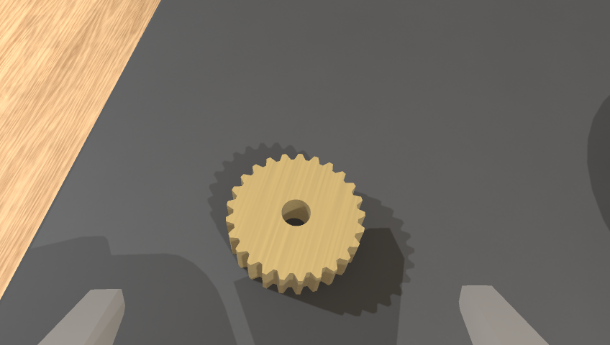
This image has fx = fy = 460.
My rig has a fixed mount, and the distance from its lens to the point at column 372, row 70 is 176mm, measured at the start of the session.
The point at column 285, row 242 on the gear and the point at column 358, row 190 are 36mm apart.
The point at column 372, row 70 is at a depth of 176mm.
